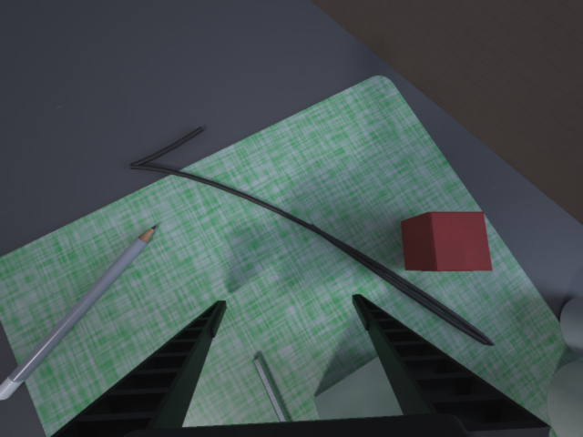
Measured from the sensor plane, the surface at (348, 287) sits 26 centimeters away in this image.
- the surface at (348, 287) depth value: 26 centimeters.
